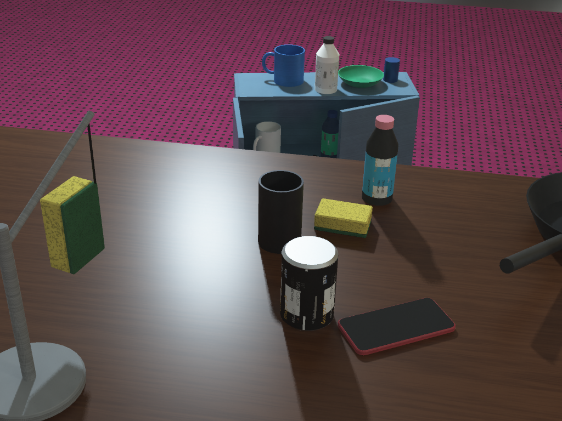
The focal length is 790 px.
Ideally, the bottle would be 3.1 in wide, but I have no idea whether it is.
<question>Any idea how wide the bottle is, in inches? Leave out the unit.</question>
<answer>2.1</answer>
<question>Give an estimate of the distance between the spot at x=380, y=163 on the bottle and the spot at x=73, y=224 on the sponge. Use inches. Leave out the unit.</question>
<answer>21.4</answer>
